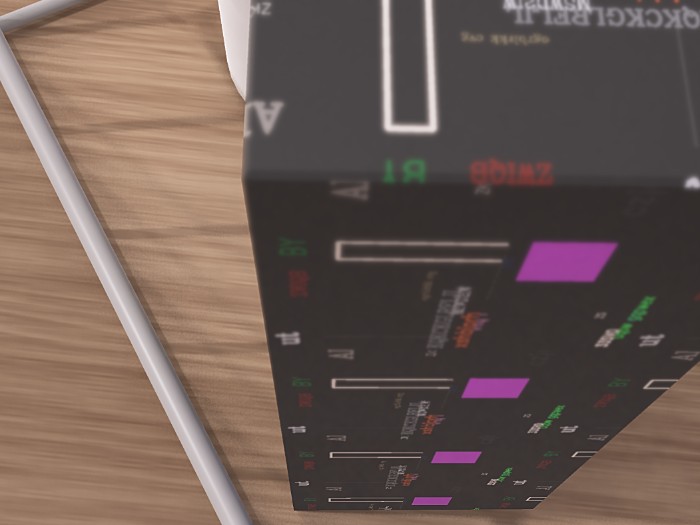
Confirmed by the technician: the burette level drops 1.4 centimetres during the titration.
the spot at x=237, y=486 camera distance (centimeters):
30.5
